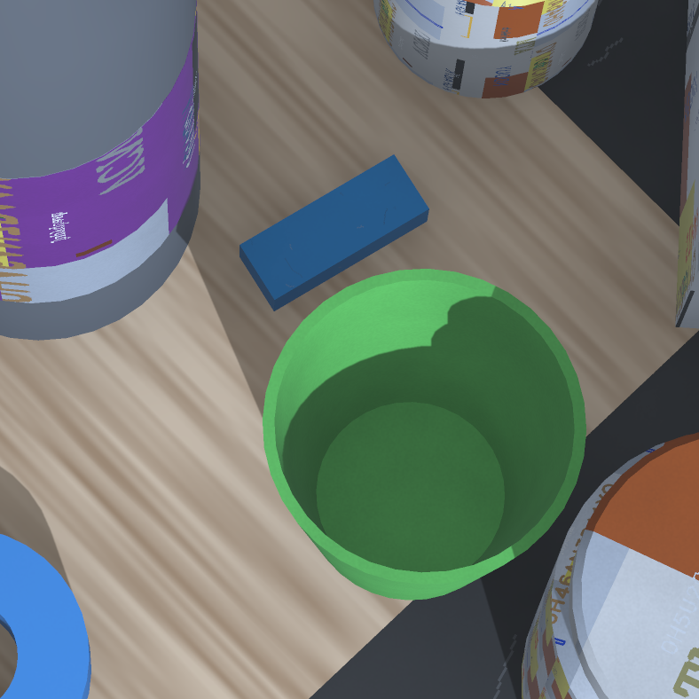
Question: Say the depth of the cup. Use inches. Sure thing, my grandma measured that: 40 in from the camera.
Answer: It's 40 in away.

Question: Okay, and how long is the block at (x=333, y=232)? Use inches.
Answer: It's 1.8 in long.

